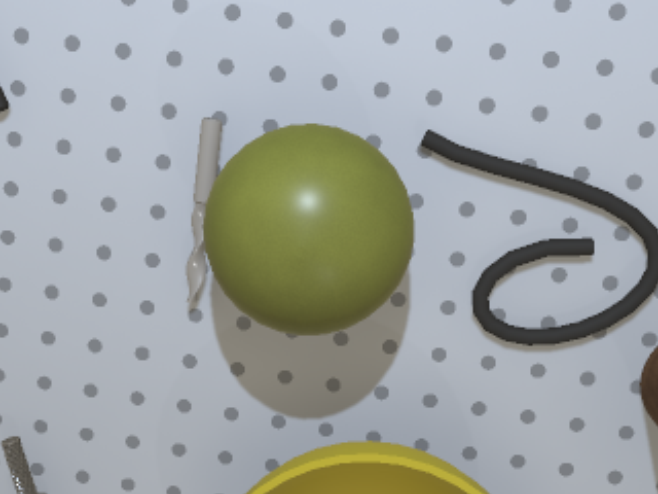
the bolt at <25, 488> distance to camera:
36.7 cm
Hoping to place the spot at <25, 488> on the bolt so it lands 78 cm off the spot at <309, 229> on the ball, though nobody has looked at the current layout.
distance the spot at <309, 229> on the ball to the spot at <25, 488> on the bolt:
18.3 cm
